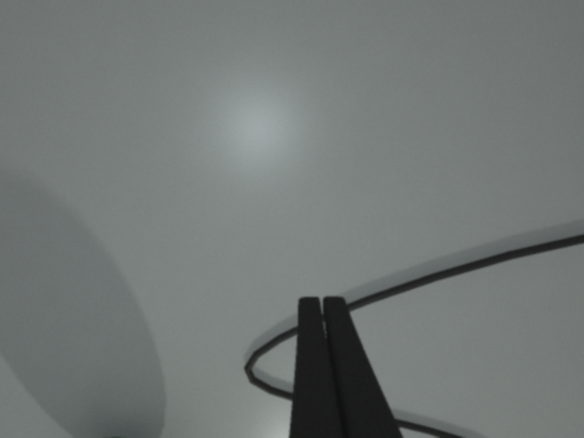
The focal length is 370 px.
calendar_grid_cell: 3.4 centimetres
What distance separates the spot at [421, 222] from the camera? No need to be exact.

About 15 centimetres from the camera.

